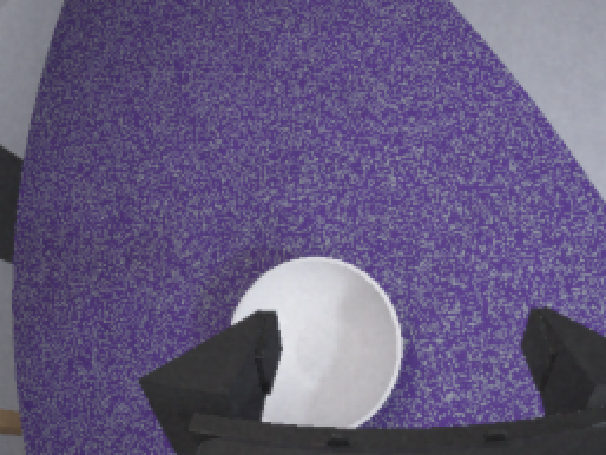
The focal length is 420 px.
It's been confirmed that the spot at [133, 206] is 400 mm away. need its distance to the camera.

The camera is 400 mm from the spot at [133, 206].

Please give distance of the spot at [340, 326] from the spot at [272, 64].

257 mm

